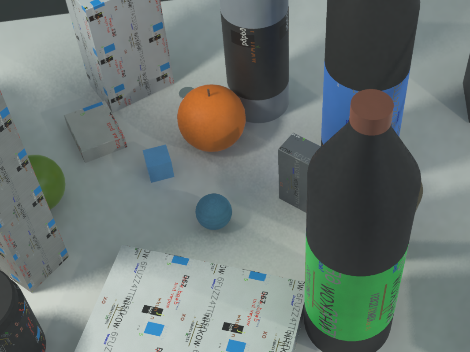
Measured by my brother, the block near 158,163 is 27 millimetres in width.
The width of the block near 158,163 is 27 millimetres.
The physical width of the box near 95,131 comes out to 52 millimetres.
